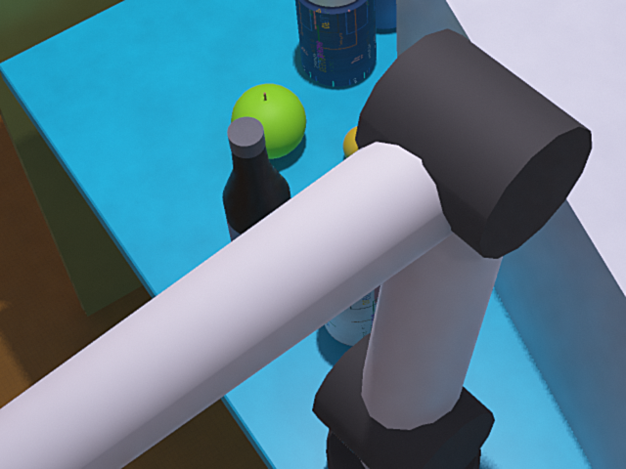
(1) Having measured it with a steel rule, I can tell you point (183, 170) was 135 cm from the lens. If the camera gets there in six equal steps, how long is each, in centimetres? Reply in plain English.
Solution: Going by the figure you gave, it's 22.5 cm.
